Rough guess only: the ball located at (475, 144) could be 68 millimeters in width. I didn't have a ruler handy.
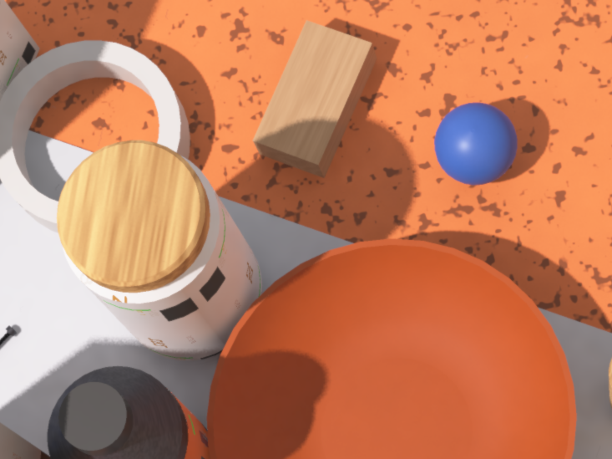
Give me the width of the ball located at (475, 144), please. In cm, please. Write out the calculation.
Distance from the camera: about 100.4 cm
Edge pixels: (439, 125), (512, 162)
Size in the image = sqrt((512 - 439)^2 + (162 - 125)^2) = 82 px
Focal length: about 2100 px
True size = distance from the camera * size in the image / focal length = 100.4 * 82 / 2100 = 3.9 cm
